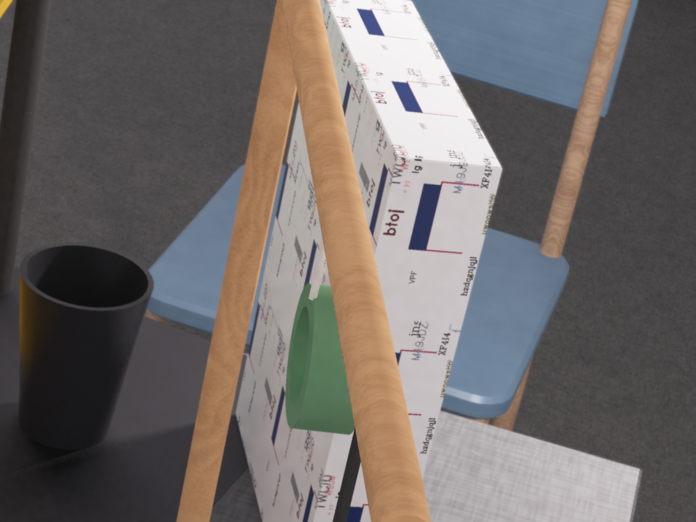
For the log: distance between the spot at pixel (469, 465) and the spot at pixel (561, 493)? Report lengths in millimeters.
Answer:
56mm
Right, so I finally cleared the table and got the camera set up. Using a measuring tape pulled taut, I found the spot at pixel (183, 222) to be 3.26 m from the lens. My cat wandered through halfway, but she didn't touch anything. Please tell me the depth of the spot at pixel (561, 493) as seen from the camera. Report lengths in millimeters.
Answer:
1140mm
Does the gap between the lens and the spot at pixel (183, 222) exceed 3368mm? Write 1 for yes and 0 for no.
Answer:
0
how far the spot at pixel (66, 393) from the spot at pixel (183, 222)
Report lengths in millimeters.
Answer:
2204mm
